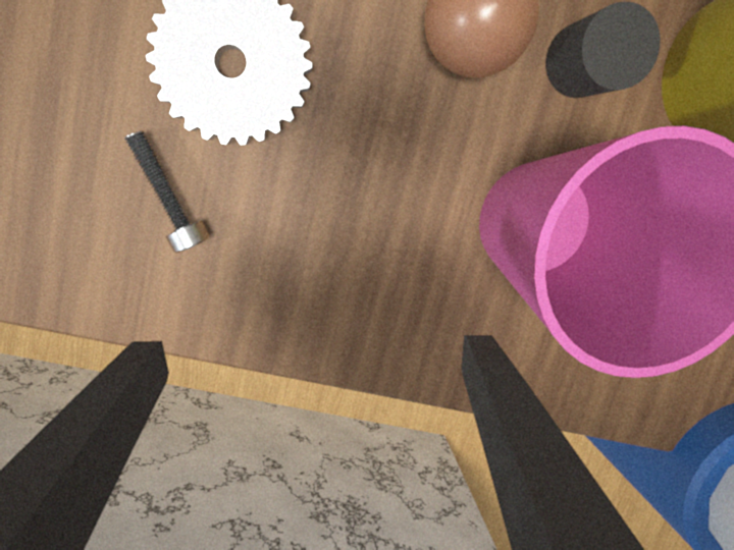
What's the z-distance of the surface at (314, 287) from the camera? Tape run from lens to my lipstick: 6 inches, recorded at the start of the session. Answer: 8.6 inches
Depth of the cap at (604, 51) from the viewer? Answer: 7 inches
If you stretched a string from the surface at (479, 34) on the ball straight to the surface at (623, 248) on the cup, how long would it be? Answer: 3.9 inches
